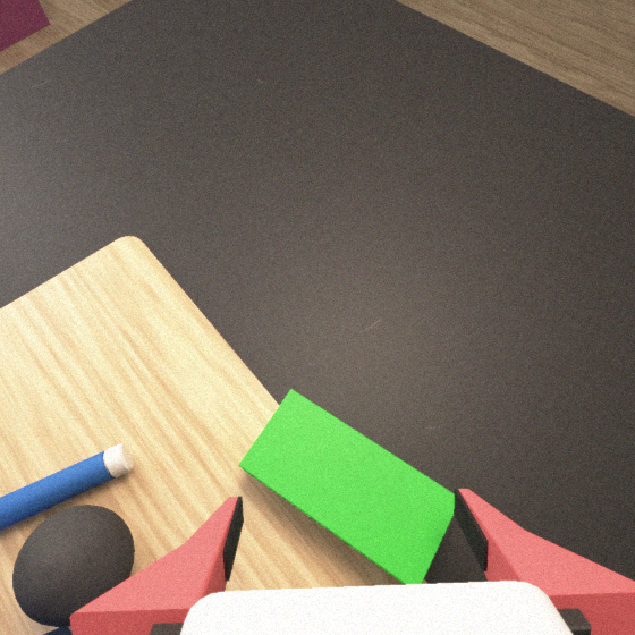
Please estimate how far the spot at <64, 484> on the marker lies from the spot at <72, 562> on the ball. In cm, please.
4.7 centimetres.

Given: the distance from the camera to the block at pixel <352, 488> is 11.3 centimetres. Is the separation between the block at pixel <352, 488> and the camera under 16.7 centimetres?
Yes.

